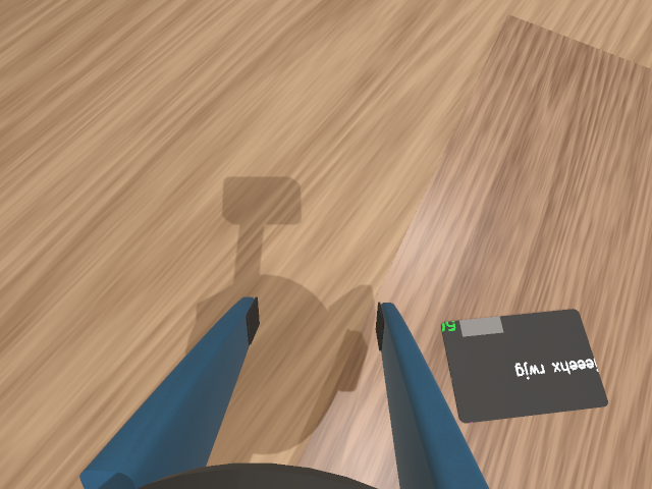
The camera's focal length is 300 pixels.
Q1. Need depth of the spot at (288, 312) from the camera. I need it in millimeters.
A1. 181

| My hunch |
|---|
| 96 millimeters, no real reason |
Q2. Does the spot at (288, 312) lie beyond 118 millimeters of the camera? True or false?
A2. True

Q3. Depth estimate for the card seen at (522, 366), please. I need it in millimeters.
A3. 174

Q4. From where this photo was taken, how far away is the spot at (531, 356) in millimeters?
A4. 176

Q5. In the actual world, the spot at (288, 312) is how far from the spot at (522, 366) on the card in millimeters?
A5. 138

